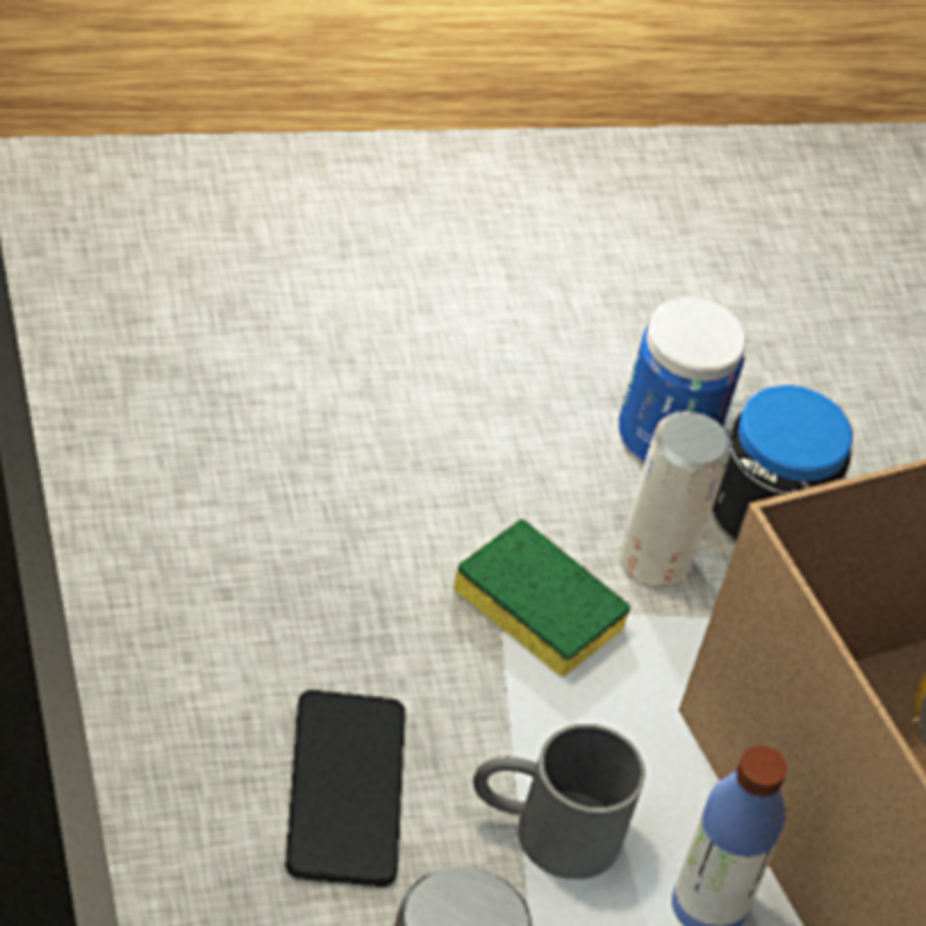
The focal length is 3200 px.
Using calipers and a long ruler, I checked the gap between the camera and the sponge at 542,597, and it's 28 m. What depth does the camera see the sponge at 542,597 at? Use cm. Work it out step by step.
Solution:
28 m can't be right, so I'll go by the picture.
Real size ≈ 7.2 cm
Edge pixels: (510, 633), (573, 557)
Size in pixels = √((573 − 510)² + (633 − 557)²) = 99 px
Depth = focal length × real size ÷ size in pixels = 3200 × 7.2 ÷ 99 = 232.7 cm
